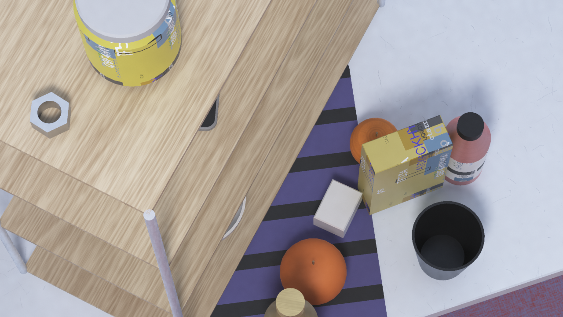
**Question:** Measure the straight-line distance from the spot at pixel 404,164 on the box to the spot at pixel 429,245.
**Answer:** 0.5 ft

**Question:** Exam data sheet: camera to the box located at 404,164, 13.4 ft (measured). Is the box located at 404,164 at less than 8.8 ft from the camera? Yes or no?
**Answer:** no

